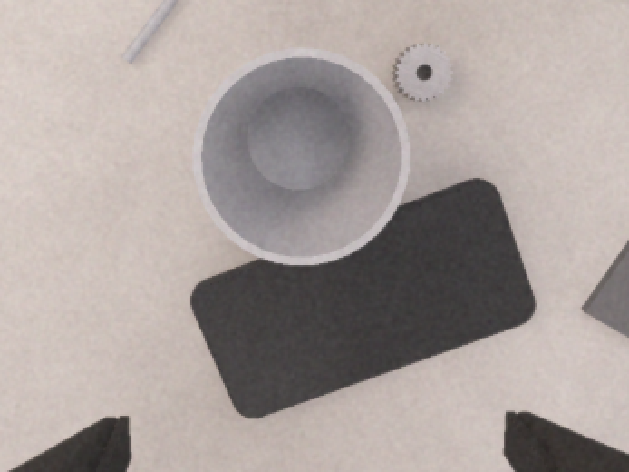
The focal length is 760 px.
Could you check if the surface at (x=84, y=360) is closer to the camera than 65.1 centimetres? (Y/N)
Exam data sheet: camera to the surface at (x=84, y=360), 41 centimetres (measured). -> Y
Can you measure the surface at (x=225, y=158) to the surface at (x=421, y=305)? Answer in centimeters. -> 13.6 centimetres
